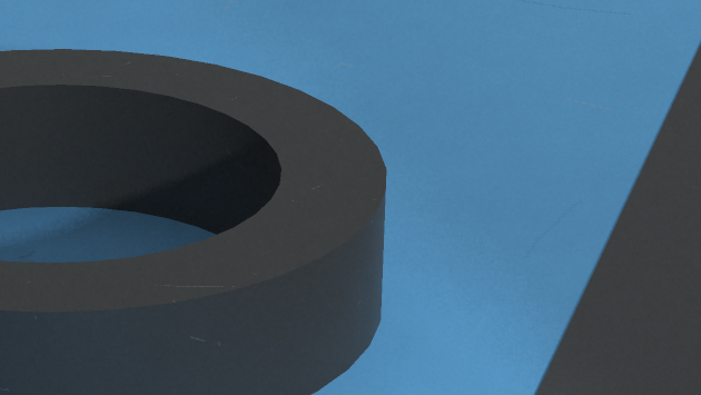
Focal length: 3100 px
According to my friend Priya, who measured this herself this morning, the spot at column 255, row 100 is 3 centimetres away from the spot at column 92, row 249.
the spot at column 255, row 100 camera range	42 centimetres
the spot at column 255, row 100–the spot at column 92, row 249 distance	3 centimetres
